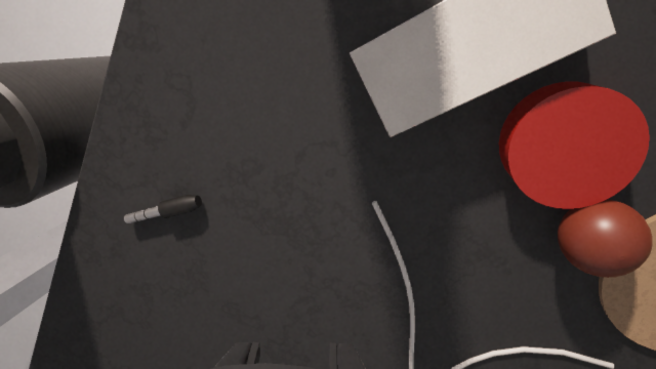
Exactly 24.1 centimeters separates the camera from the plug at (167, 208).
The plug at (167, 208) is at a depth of 24.1 centimeters.
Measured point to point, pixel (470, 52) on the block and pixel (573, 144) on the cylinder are 6.5 centimeters apart.
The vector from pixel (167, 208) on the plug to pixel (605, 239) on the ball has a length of 23.4 centimeters.
